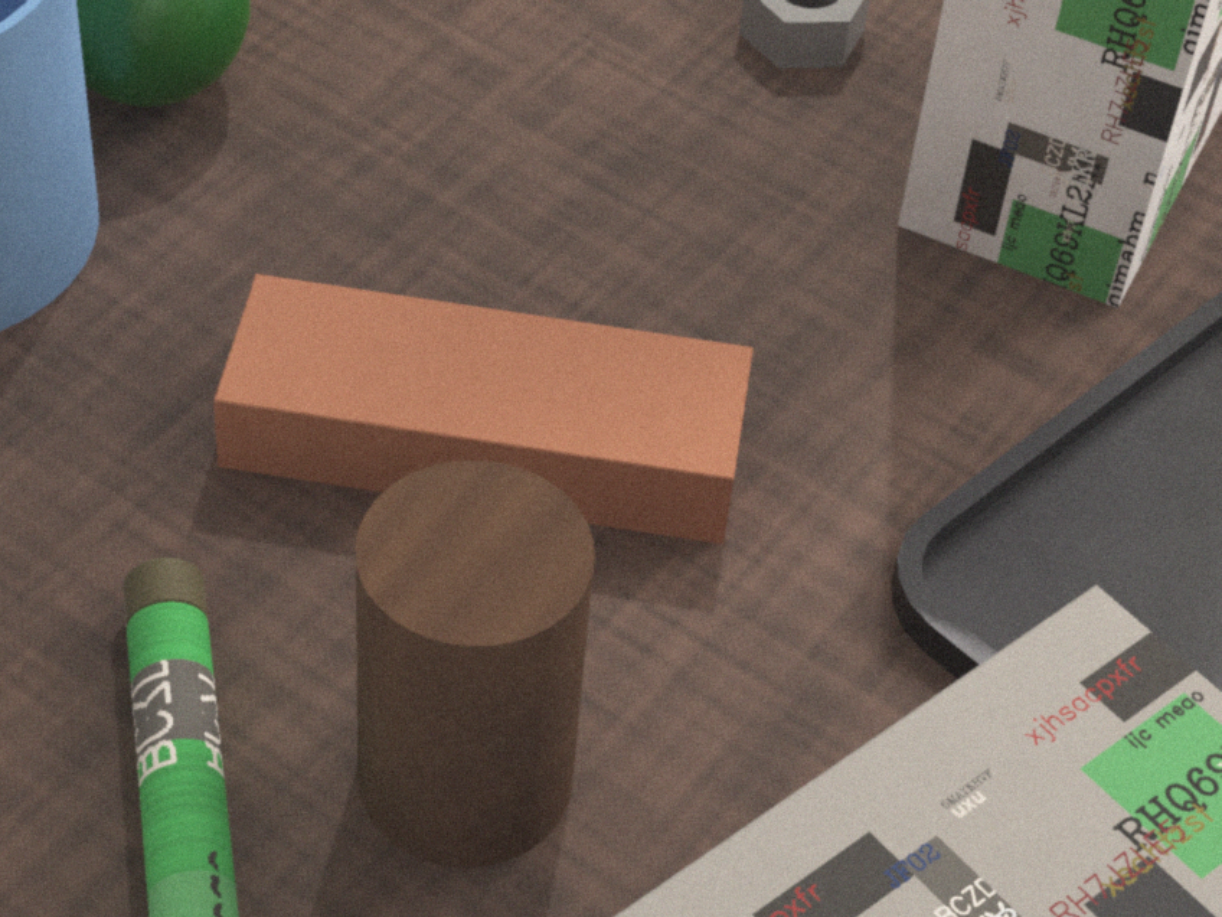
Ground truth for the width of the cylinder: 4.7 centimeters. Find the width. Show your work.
Actual span = 4.7 cm (your figure)
No estimate is needed, so the answer is 4.7 cm.
